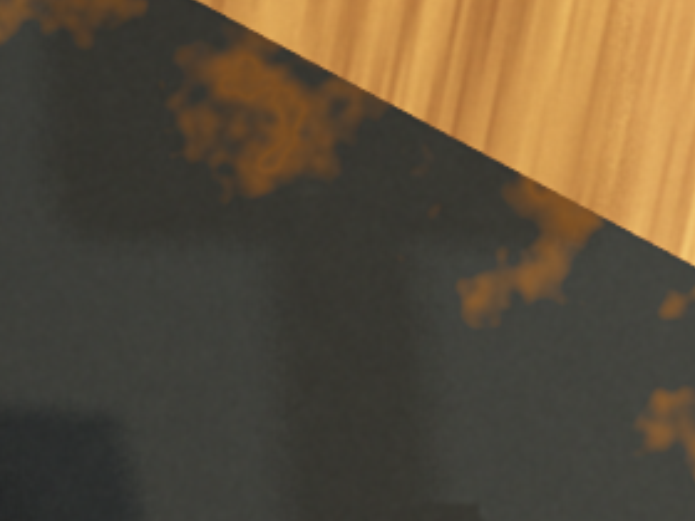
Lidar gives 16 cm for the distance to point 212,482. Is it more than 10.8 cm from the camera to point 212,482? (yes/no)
Yes.
